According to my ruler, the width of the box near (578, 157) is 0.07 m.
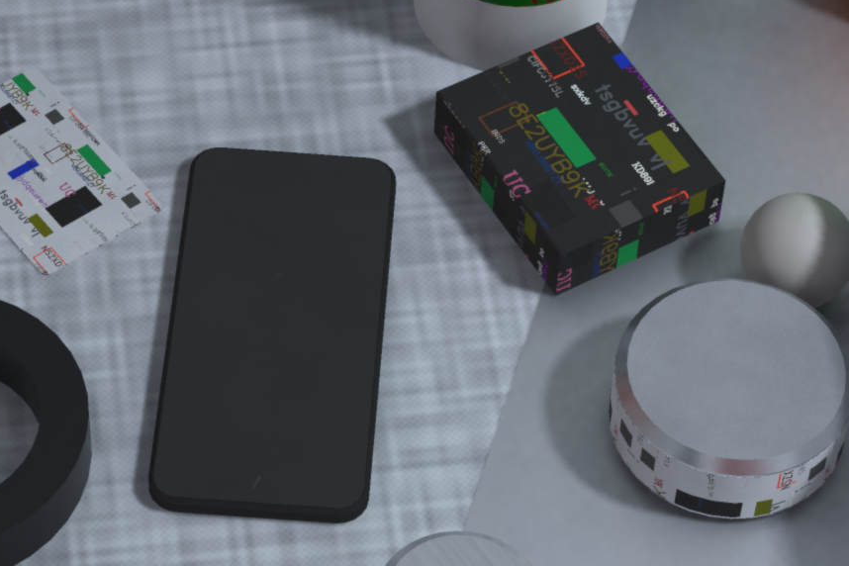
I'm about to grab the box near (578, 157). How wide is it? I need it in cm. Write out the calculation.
Actual size ≈ 7.0 cm (your figure)
No estimate is needed, so the answer is 7.0 cm.
